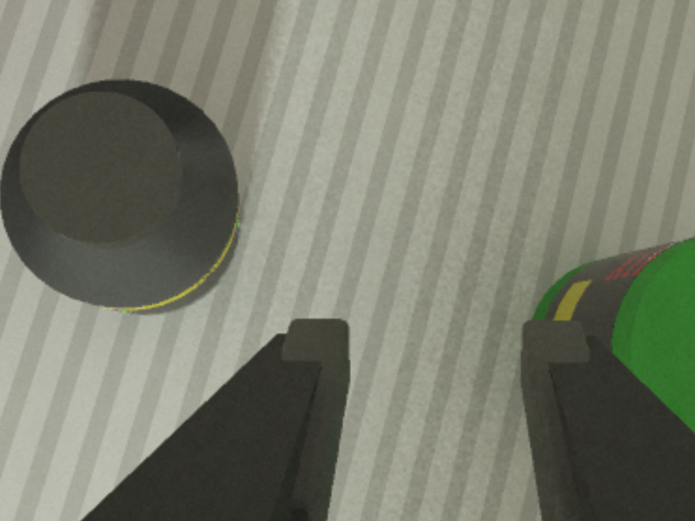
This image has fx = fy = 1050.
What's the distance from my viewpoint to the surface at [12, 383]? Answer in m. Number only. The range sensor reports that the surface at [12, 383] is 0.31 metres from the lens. 0.31
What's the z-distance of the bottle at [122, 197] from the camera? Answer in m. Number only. 0.206
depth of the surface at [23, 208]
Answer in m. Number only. 0.227
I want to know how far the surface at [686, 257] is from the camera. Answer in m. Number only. 0.234
